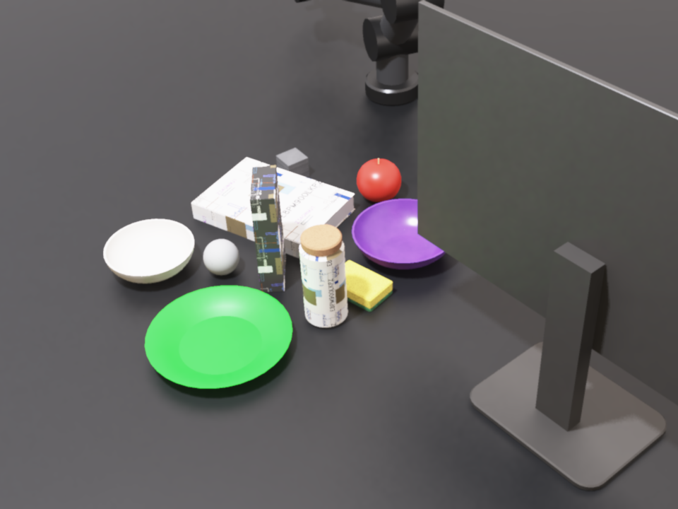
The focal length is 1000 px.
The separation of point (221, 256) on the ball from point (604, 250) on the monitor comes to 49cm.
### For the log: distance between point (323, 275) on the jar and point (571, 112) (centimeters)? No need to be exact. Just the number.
36

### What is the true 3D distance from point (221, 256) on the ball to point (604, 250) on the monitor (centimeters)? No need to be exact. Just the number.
49

